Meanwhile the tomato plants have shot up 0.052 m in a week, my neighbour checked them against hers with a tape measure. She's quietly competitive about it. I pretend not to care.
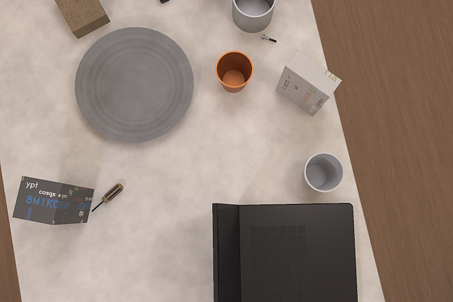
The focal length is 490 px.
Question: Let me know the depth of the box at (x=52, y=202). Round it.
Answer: Close to 0.8 m.

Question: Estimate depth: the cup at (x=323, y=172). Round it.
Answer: Somewhere near 1 m.

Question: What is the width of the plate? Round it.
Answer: Just about 0.25 m.

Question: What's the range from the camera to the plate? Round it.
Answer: 1.03 m or so.

